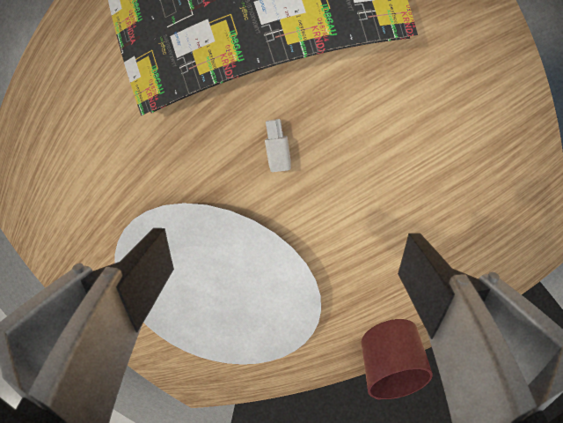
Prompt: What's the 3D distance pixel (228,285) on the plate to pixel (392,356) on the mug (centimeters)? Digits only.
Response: 20.5

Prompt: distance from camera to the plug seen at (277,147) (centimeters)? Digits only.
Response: 21.2

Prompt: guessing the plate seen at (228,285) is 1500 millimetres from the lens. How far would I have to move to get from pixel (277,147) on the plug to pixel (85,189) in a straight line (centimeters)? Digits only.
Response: 23.4

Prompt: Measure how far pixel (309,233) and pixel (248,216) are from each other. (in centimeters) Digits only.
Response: 6.1

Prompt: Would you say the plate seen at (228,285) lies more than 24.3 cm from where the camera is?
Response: Yes

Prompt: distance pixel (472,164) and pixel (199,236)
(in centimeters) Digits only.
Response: 27.9

